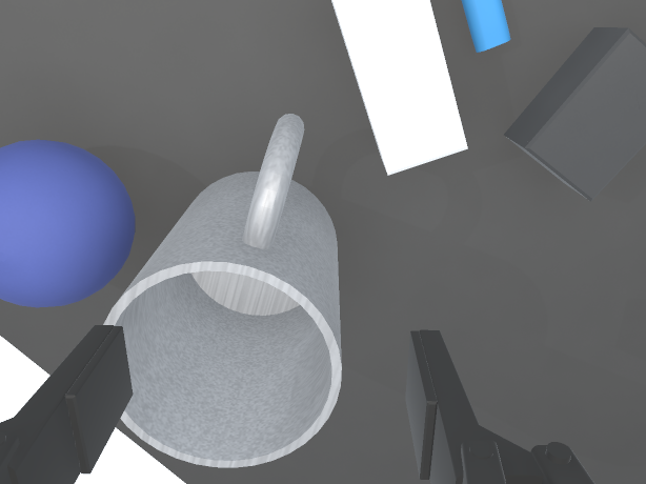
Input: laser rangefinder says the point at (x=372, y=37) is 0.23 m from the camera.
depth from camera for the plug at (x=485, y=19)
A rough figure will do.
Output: 0.25 m.
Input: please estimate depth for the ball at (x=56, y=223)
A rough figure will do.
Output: It's 0.23 m away.
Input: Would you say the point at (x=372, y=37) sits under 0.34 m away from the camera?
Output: yes
